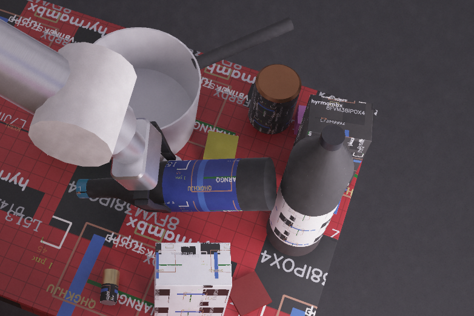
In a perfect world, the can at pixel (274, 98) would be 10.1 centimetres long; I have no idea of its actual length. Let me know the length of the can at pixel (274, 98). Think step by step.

Distance ~ 135.6 cm
Edges: (263, 132), (284, 65)
Span in the image = sqrt((284 - 263)**2 + (132 - 65)**2) = 70 px
Focal length ~ 820 px
True span = distance * span in the image / focal length = 135.6 * 70 / 820 = 11.6 cm
